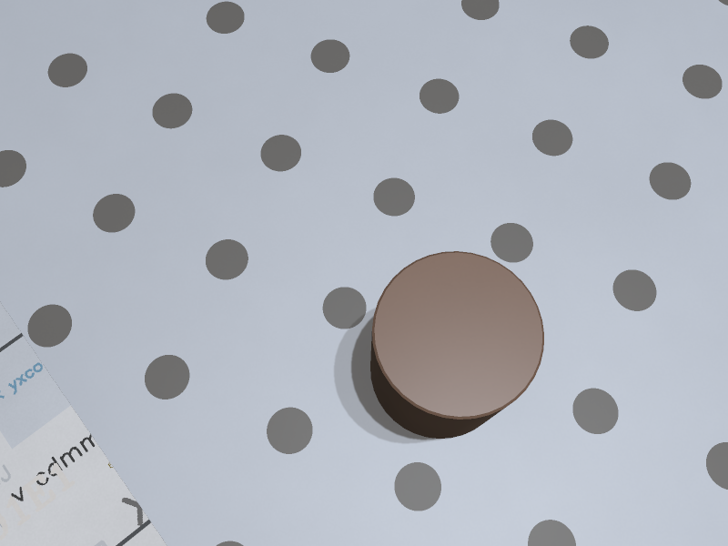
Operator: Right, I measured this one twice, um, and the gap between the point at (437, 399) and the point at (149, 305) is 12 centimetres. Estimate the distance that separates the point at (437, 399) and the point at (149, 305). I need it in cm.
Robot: 12 centimetres
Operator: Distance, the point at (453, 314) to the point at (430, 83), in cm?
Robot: ~12 centimetres
